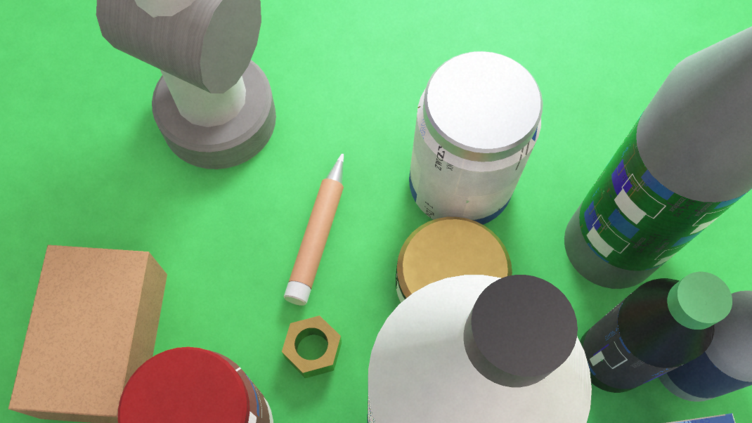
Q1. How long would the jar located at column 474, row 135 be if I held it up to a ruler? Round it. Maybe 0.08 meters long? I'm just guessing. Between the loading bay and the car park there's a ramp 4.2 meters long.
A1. 0.12 meters

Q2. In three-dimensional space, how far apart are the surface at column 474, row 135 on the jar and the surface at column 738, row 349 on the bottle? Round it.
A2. 0.21 meters

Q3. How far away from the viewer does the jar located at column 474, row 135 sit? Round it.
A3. 0.43 meters

